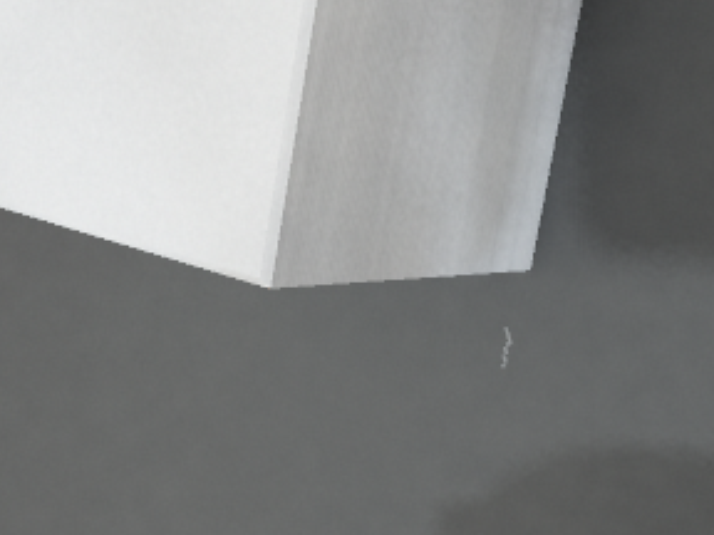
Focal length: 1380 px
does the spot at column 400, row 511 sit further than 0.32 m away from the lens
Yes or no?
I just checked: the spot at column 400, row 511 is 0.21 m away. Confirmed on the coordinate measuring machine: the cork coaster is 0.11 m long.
No
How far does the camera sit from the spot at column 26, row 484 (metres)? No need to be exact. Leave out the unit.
0.26
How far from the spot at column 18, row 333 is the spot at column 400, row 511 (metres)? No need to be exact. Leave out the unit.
0.09
